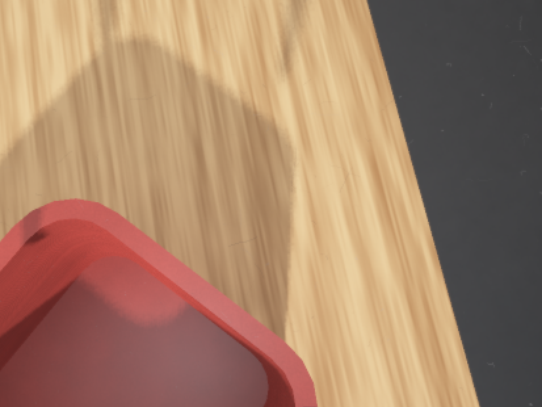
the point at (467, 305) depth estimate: 26.4cm
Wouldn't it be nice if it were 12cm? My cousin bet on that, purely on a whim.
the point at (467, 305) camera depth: 26.4cm
